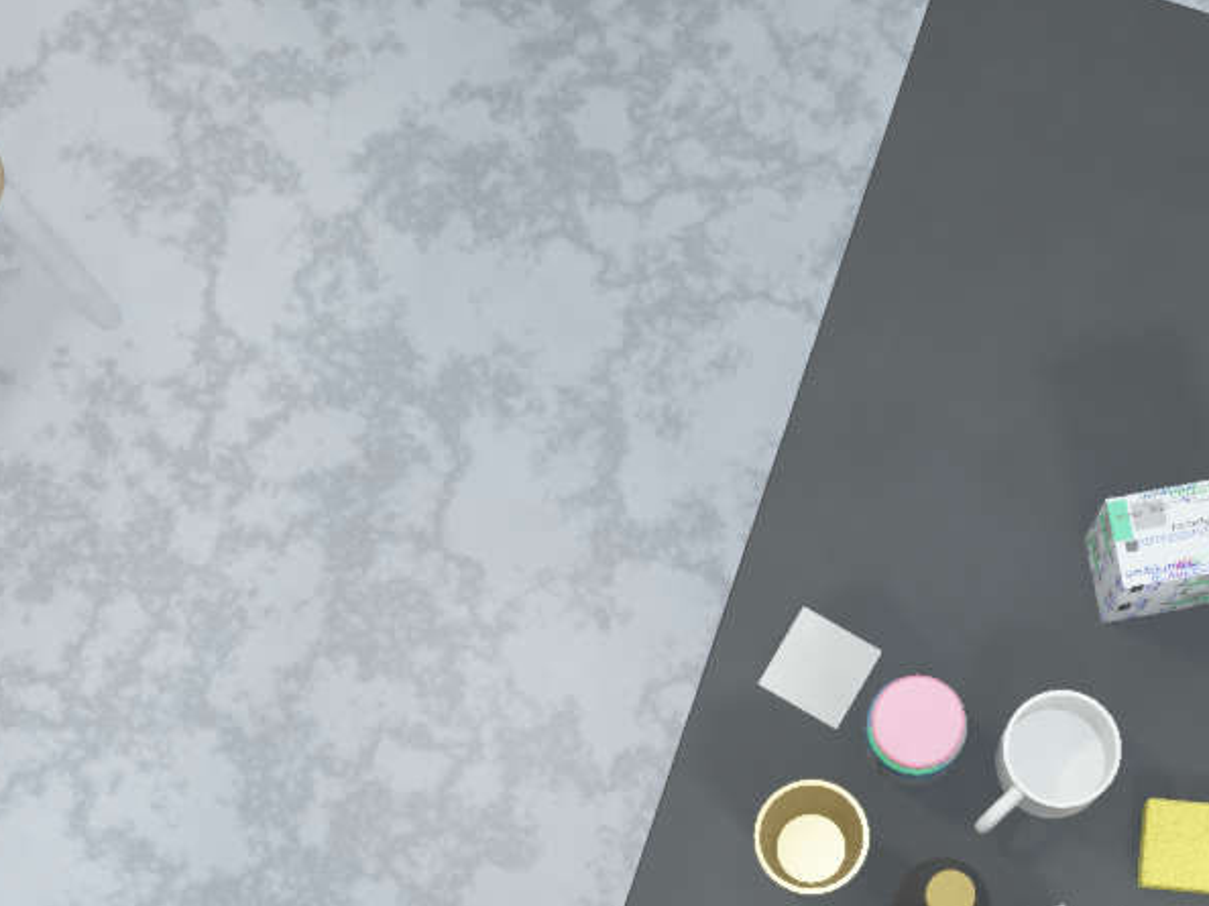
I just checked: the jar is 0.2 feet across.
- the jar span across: 0.2 feet
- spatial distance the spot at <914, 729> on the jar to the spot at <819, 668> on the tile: 0.4 feet
